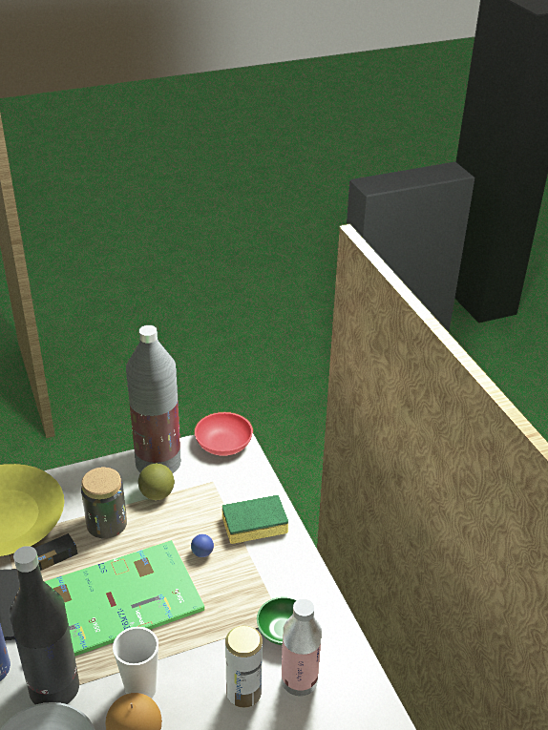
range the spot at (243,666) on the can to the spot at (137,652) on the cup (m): 0.18
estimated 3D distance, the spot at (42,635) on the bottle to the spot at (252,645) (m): 0.29
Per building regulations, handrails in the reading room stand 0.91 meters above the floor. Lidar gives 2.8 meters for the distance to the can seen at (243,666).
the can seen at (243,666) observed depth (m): 2.8
